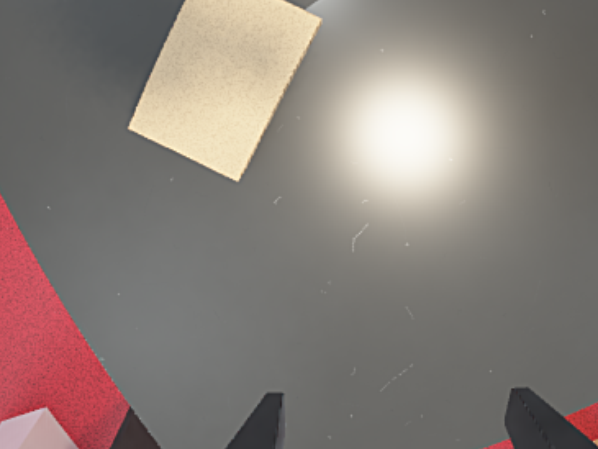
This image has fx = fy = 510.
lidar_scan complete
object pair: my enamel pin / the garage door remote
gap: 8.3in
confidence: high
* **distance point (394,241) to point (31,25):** 15.1in
